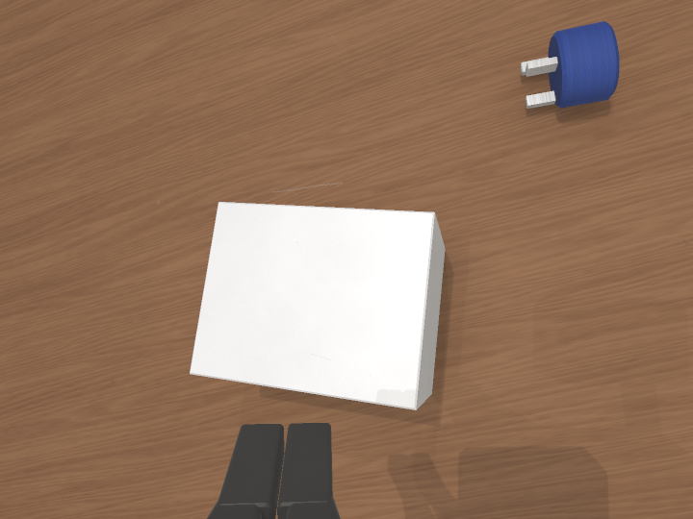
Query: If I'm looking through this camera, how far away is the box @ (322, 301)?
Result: That's 218 millimeters.
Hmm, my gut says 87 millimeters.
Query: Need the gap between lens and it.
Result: 218 millimeters from the camera.
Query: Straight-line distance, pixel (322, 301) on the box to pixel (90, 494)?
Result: Just about 233 millimeters.
